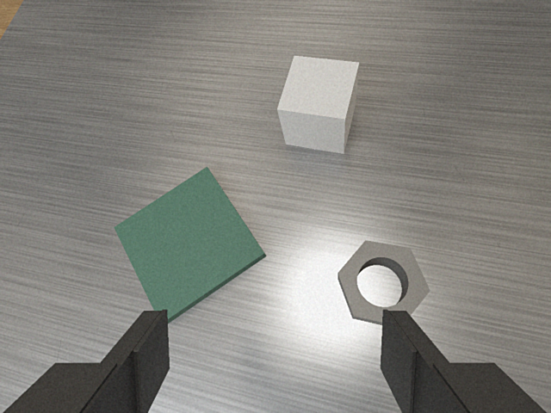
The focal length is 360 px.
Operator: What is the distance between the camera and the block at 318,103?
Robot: Somewhere near 201 millimetres.
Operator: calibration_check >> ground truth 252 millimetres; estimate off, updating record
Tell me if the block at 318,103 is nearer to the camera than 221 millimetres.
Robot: No.
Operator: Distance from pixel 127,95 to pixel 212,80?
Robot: Straight line: 83 millimetres.
